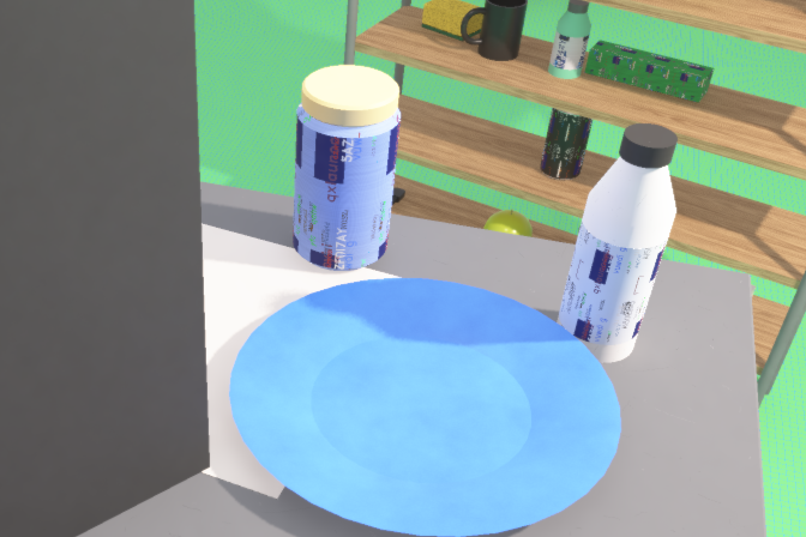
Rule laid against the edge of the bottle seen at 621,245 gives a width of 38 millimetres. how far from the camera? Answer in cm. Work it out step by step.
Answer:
True size: about 3.8 cm, as given
Edge pixels: (580, 228), (663, 254)
Size in the image = sqrt((663 - 580)^2 + (254 - 228)^2) = 87 px
Focal length: about 1060 px
Distance = focal length * true size / size in the image = 1060 * 3.8 / 87 = 46.3 cm
